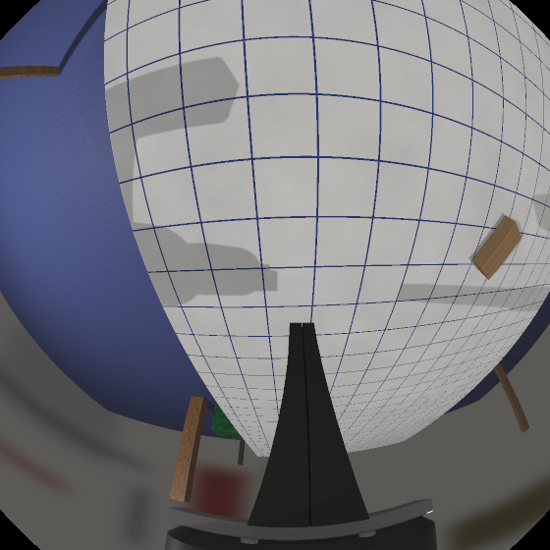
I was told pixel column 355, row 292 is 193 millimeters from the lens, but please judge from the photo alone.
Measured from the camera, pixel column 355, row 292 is 158 millimeters away.
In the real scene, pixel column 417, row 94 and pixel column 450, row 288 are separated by 154 millimeters, point to point.
